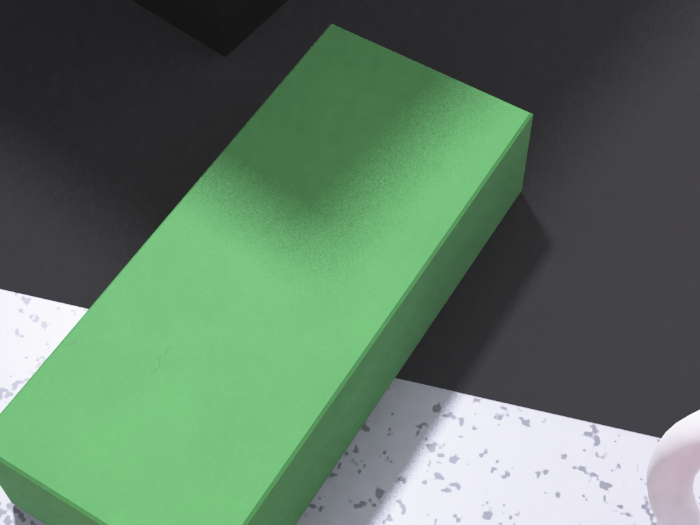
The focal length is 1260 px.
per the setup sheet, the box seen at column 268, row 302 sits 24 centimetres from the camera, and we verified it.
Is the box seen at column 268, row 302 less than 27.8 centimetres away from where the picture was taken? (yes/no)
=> yes
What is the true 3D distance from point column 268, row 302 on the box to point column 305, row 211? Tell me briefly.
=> I get 2.2 centimetres.
